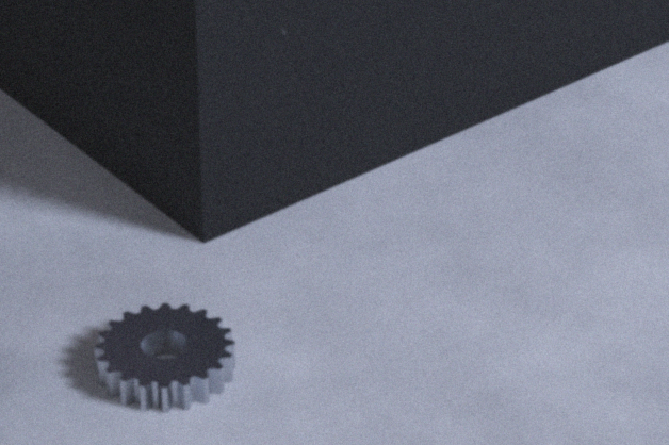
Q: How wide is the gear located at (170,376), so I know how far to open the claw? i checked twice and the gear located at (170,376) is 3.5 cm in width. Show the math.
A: Physical size ≈ 3.5 cm (as stated)
No estimate is needed, so the answer is 3.5 cm.
